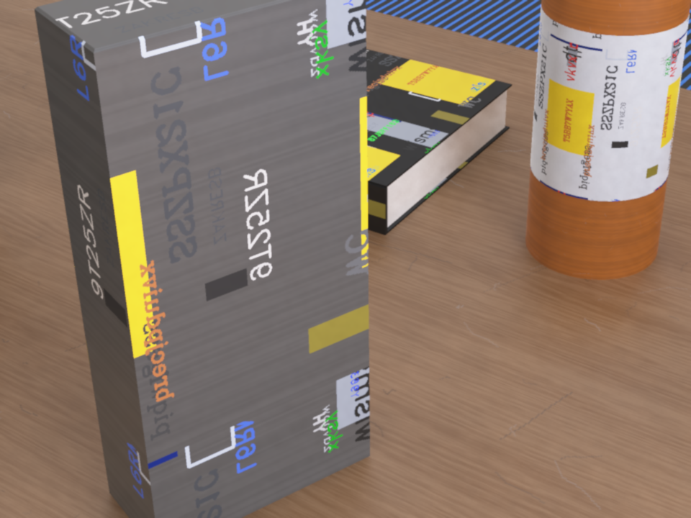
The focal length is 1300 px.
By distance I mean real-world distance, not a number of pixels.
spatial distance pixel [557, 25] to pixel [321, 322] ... 17.5cm
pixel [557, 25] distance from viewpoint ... 52.2cm
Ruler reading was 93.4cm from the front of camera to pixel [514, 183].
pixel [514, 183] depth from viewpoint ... 93.4cm
